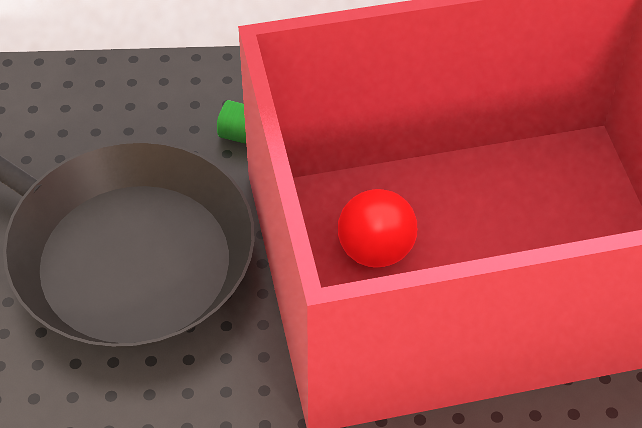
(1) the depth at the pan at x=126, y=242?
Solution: 47.2 in
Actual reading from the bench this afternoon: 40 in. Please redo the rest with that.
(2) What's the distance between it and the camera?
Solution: 40 in
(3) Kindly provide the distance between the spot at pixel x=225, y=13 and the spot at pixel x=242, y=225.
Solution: 14.4 in
